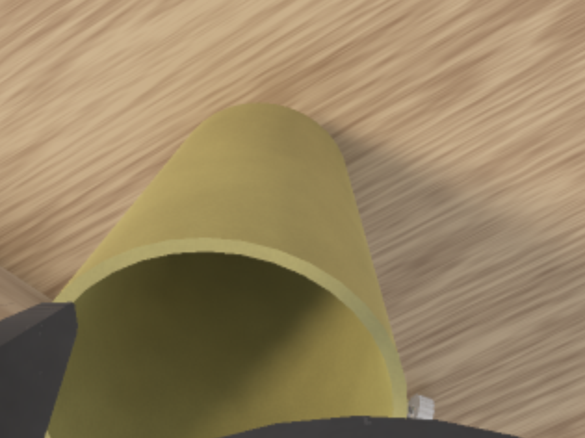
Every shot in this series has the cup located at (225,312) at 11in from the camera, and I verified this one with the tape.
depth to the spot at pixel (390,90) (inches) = 10.9
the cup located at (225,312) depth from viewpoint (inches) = 11
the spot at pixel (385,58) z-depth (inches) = 10.8
